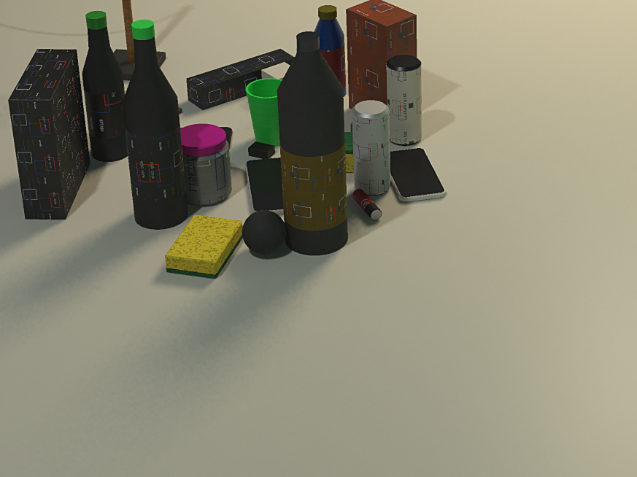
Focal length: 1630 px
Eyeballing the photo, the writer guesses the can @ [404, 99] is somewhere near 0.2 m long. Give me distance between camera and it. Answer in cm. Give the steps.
Real span ≈ 14.1 cm
Endpoints: (404, 55), (404, 145)
Span in pixels = 145 − 55 = 90 px
Depth = focal length × real span ÷ span in pixels = 1630 × 14.1 ÷ 90 = 255.4 cm
